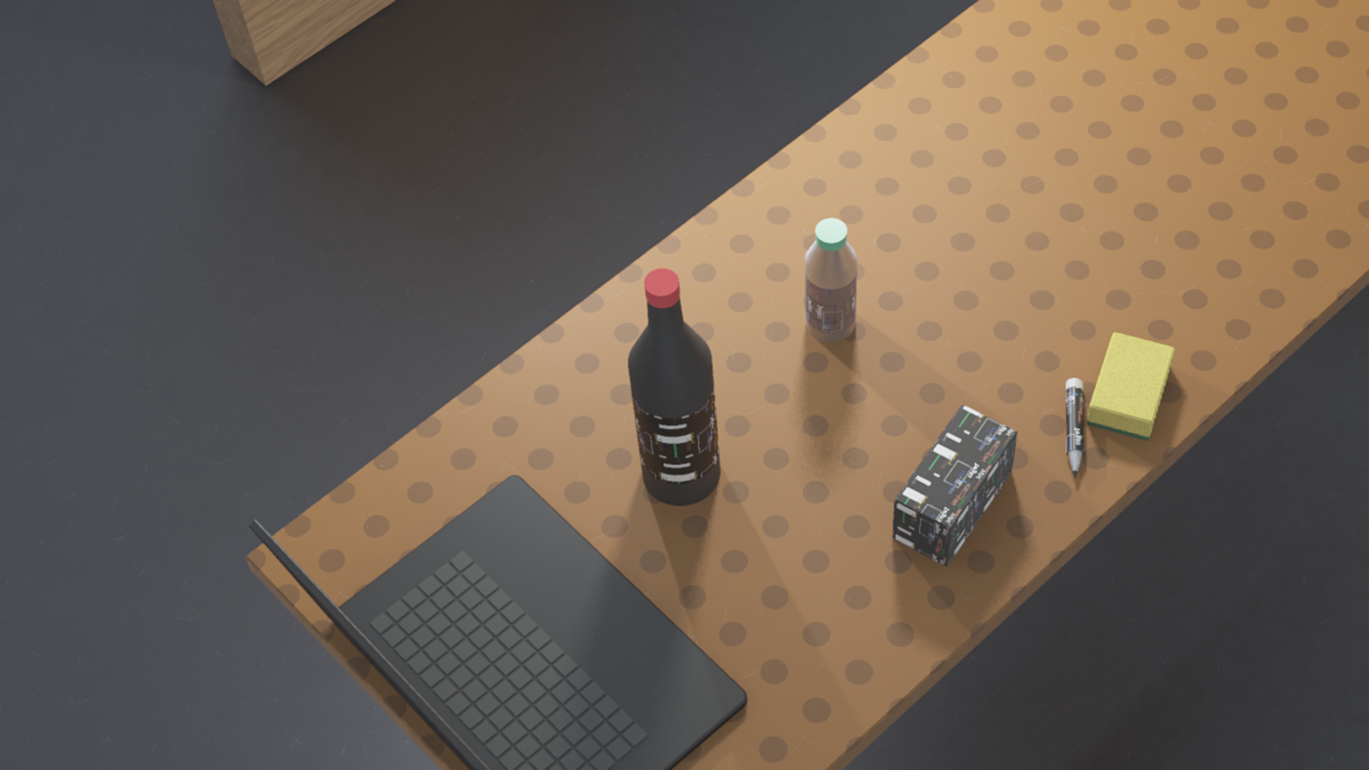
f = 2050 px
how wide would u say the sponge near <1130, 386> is 6 cm
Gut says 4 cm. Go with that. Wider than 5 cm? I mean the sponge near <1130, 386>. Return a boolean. true
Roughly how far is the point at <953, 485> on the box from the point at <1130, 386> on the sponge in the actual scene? 23 cm
